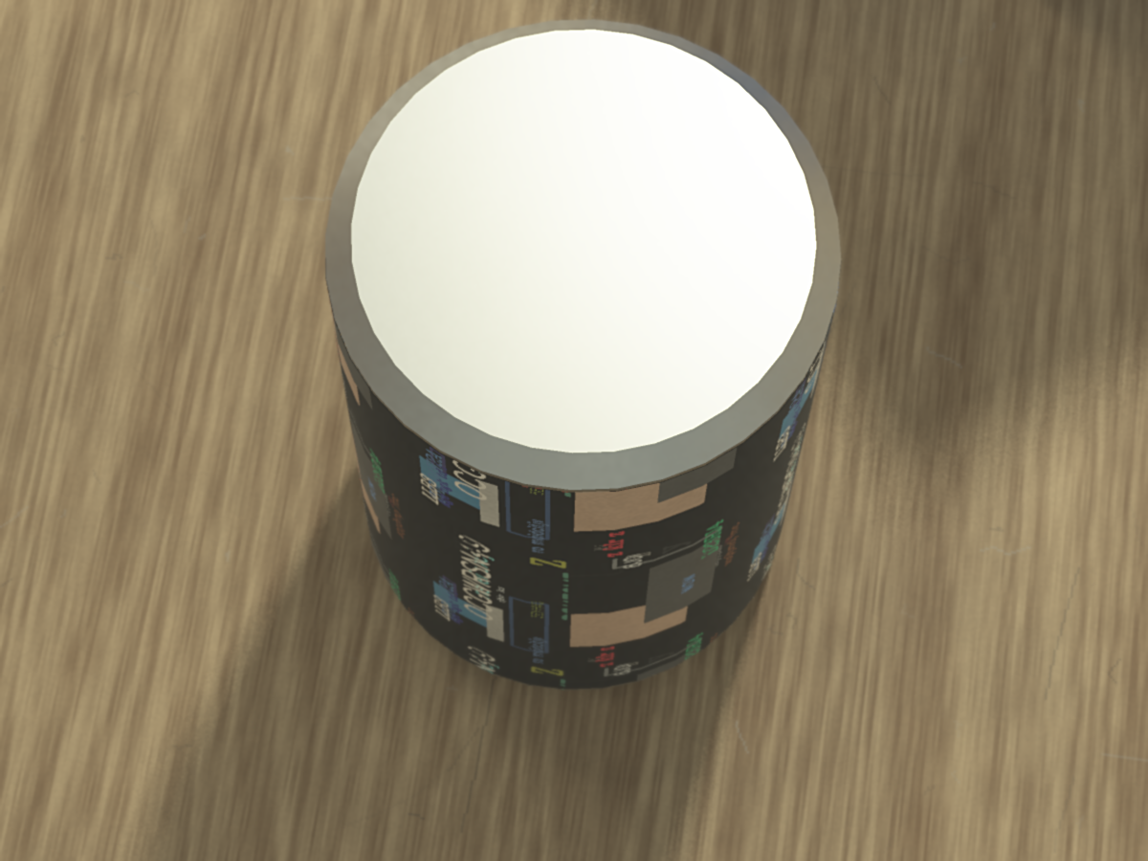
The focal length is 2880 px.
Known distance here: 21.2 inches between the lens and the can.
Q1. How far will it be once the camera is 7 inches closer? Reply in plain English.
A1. That would be 14.2 inches.

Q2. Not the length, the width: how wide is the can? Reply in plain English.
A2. Measured across, the can comes to 3.8 inches.

